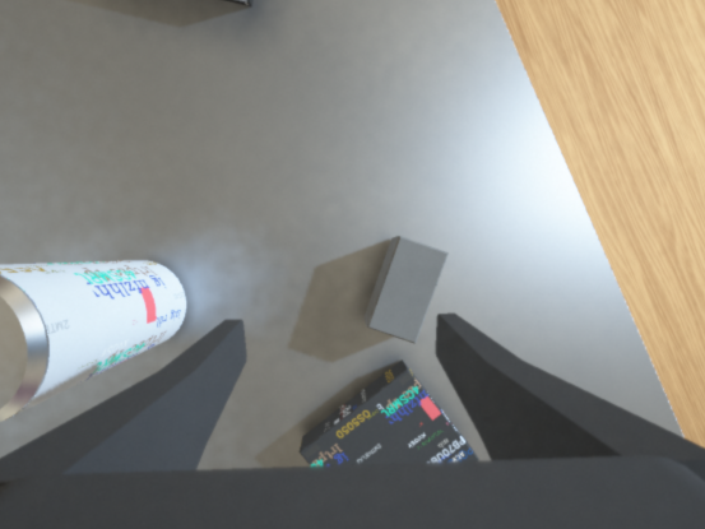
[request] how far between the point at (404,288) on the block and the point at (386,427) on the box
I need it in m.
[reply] 0.103
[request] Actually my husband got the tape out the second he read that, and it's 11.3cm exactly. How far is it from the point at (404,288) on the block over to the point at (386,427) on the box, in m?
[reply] 0.113
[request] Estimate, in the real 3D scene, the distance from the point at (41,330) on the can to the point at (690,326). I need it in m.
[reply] 1.706
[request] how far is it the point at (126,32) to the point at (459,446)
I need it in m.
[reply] 0.429
